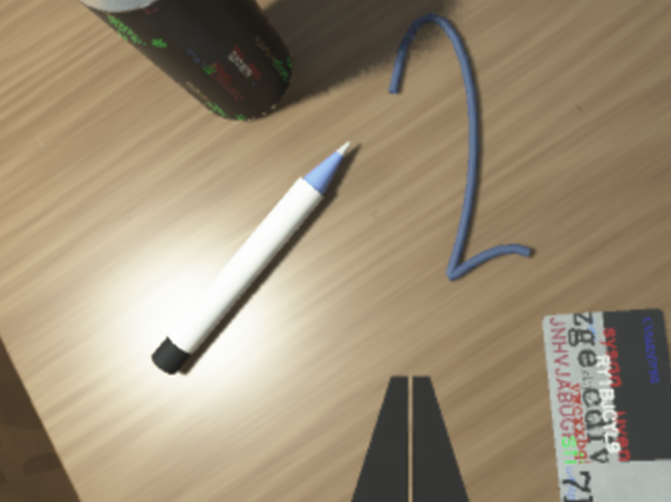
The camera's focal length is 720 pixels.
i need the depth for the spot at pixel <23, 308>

15.3 inches

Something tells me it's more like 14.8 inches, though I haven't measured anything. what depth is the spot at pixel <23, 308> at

15.3 inches

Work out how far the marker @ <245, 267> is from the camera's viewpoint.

13.8 inches

